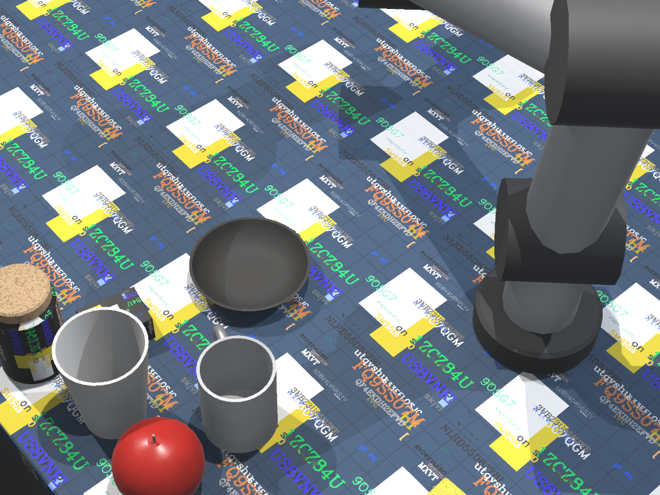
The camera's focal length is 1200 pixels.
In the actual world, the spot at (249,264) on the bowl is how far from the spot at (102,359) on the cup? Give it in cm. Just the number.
20.3
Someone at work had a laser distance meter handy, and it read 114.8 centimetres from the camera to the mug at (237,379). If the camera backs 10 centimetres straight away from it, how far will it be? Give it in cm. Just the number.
124.8
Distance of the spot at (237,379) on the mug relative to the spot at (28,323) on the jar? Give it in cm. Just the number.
20.3
